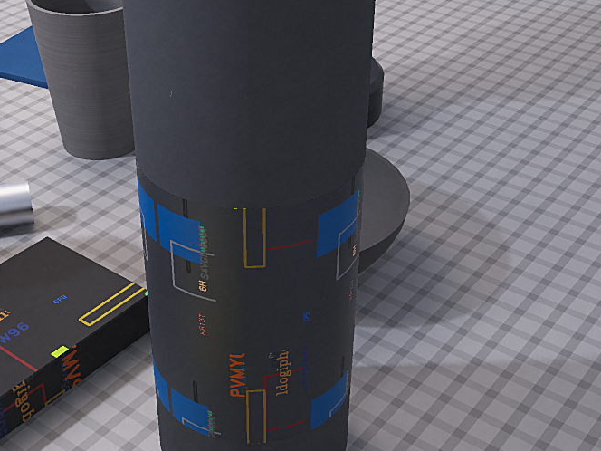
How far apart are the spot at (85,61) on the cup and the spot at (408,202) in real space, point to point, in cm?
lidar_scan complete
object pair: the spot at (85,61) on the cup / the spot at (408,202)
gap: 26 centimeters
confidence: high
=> 26 centimeters.
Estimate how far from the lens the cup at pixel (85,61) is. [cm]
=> 70.2 centimeters.
